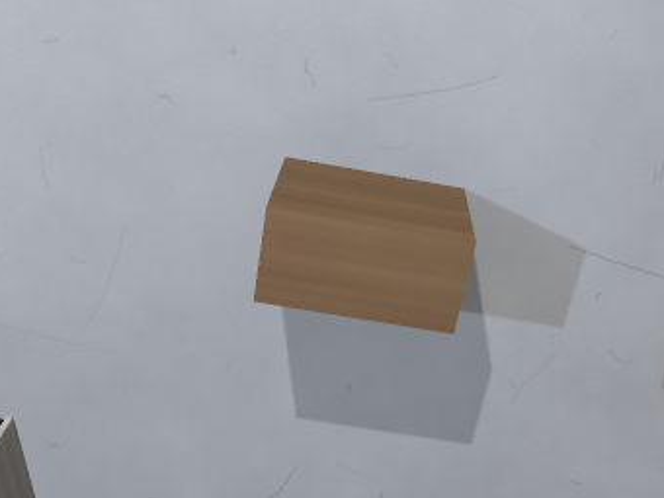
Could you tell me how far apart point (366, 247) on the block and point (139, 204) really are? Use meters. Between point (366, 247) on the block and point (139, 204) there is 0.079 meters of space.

0.079 meters.

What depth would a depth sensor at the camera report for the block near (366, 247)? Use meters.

0.211 meters.

